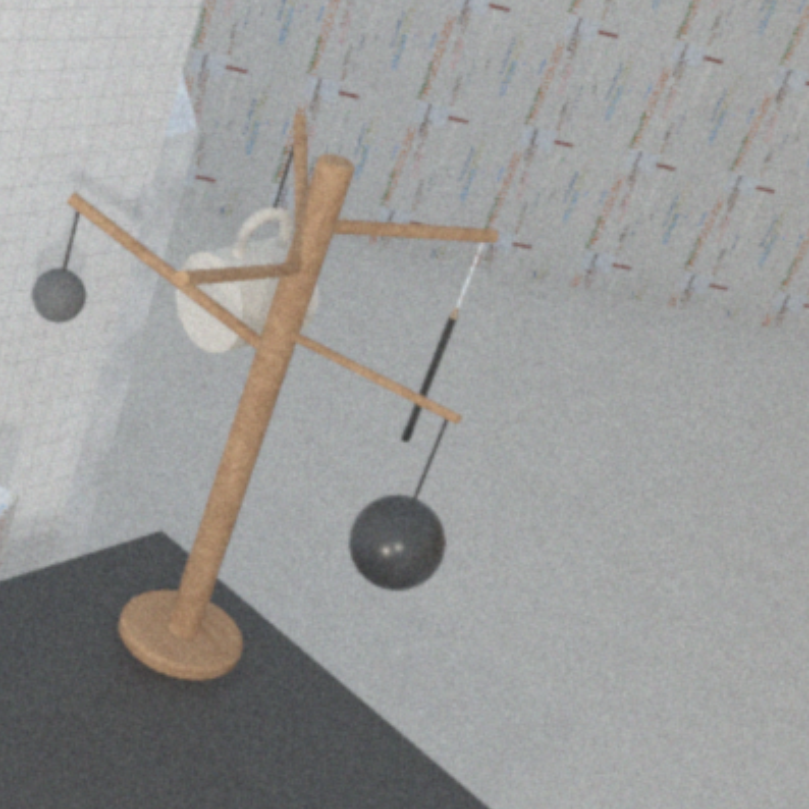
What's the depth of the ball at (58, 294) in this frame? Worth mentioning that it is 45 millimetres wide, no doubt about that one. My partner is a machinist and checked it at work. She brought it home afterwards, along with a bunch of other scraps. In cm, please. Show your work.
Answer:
Actual size = 4.5 cm (given)
Edges: (33, 294), (84, 294)
Apparent size = 84 - 33 = 51 px
Focal length: about 1610 px
Distance from the camera = focal length * actual size / apparent size = 1610 * 4.5 / 51 = 142.1 cm
